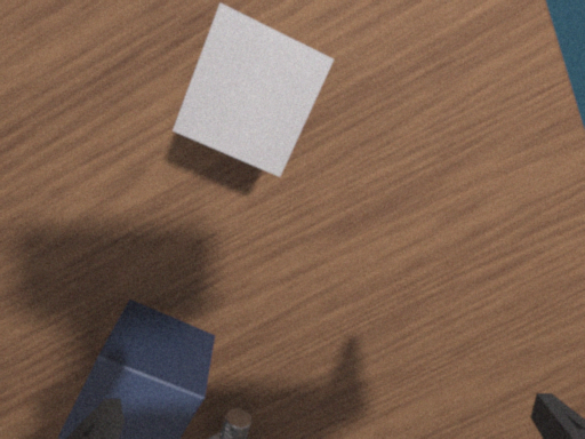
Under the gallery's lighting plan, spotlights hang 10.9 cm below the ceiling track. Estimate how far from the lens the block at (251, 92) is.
The block at (251, 92) sits about 13.7 cm away.
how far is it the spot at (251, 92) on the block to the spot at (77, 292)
14.2 cm or so.
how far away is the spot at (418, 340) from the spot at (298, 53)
My estimate is 16.7 cm.
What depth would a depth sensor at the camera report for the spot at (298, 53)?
It's 13.5 cm away.
